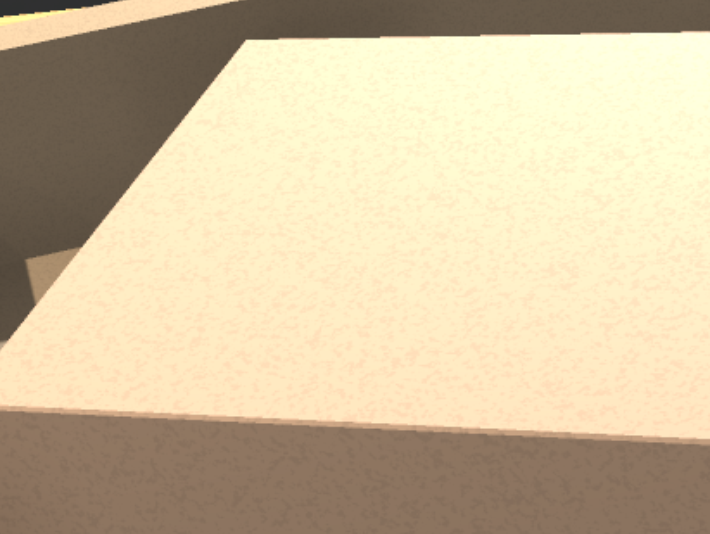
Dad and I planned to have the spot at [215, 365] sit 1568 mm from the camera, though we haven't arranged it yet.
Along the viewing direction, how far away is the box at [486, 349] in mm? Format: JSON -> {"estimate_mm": 504}
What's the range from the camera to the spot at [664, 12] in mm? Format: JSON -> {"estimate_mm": 696}
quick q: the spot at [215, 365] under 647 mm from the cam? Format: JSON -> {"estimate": true}
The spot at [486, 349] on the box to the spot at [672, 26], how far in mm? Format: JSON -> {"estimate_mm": 223}
